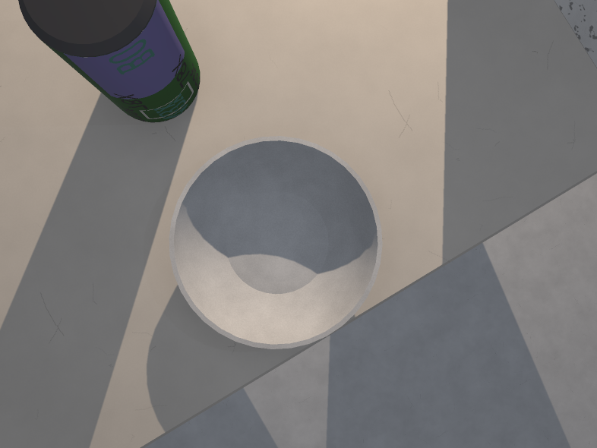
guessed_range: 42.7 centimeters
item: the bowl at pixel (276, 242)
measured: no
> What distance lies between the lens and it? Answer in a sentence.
The bowl at pixel (276, 242) is at a depth of 33.3 centimeters.
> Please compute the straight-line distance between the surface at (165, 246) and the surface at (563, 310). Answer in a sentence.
A straight line from the surface at (165, 246) to the surface at (563, 310) would be 110.9 centimeters long.
